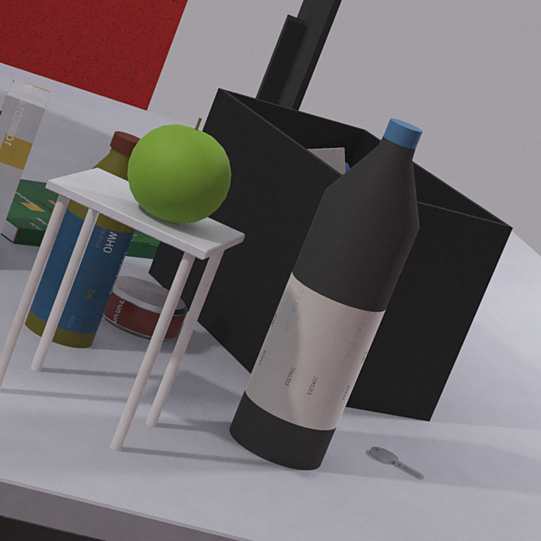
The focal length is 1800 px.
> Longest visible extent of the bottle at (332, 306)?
Approximately 32cm
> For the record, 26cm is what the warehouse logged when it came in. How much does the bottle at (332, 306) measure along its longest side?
26cm
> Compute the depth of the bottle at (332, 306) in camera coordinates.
Approximately 126cm
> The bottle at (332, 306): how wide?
Approximately 7cm
